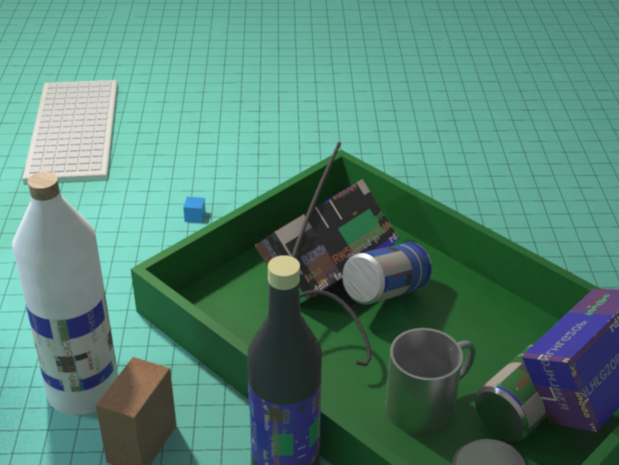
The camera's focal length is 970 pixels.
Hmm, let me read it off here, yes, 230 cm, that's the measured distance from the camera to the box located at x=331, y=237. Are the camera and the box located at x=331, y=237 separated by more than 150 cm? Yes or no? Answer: Yes.
